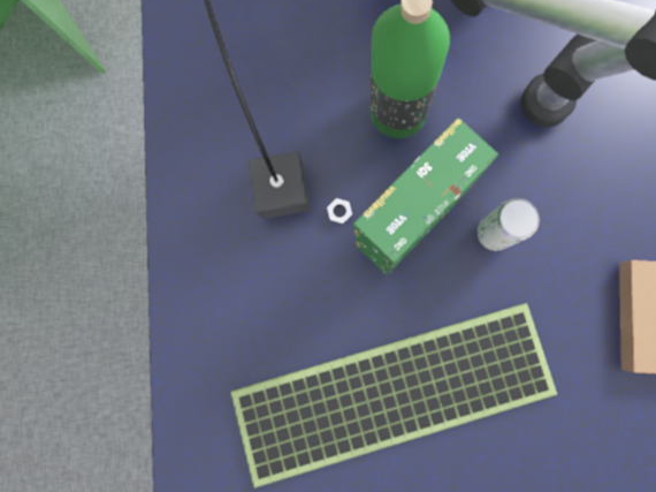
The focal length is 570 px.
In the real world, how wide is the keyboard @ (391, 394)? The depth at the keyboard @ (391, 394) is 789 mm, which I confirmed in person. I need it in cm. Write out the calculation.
Distance from the camera = 78.9 cm (your figure)
Opposite edges: (377, 348), (405, 440)
Size in the image = sqrt((405 - 377)^2 + (440 - 348)^2) = 96 px
Real size = distance from the camera * size in the image / focal length = 78.9 * 96 / 570 = 13.3 cm
